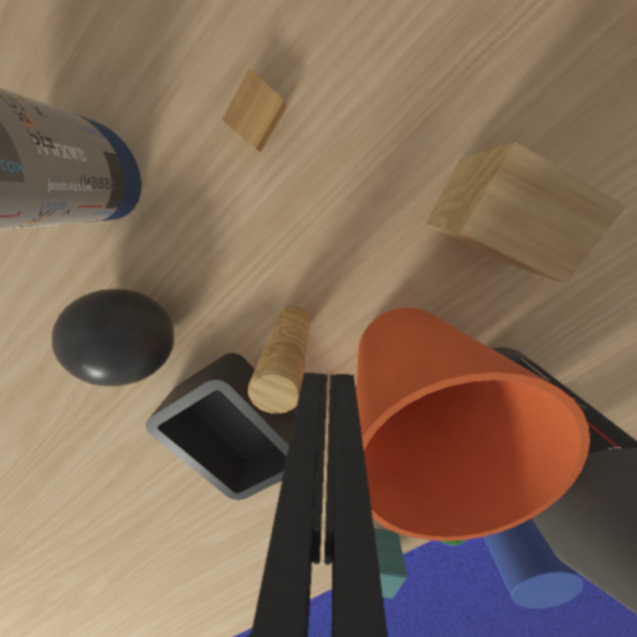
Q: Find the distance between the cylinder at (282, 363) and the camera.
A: 12 cm
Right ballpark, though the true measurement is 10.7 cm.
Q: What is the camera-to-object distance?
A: 10.7 cm
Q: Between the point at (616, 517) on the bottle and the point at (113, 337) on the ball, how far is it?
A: 20.3 cm
